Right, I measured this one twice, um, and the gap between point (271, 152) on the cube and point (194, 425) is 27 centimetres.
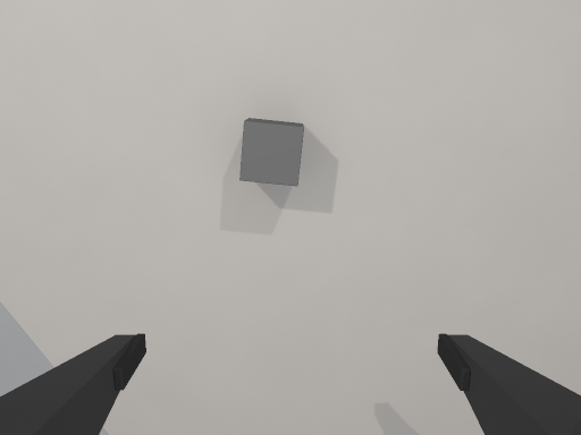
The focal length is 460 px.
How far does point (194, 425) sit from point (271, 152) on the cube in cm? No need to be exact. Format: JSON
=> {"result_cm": 27}
